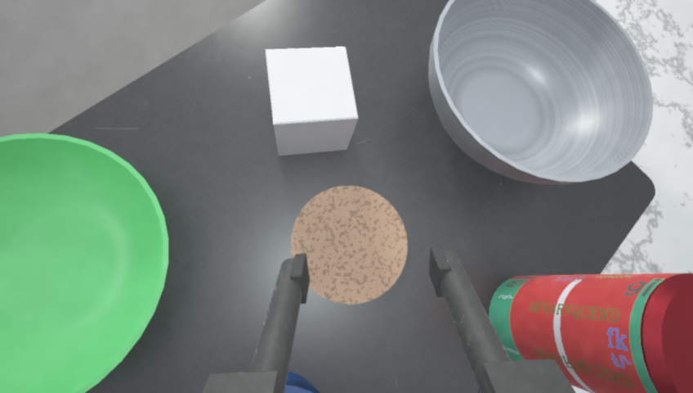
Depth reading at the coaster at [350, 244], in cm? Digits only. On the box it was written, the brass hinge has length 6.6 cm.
24.1
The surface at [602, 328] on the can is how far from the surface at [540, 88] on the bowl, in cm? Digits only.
22.7
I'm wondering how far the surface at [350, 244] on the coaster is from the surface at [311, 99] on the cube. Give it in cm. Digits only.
10.7
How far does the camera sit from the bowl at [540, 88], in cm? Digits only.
29.8
